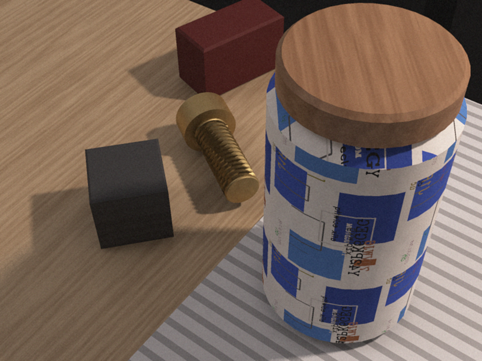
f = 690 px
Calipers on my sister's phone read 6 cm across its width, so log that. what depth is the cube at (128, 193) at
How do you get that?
Physical size ~ 3.7 cm
Edge pixels: (89, 199), (167, 188)
Size in the image = sqrt((167 - 89)**2 + (199 - 188)**2) = 79 px
Depth = focal length * physical size / size in the image = 690 * 3.7 / 79 = 32.3 cm
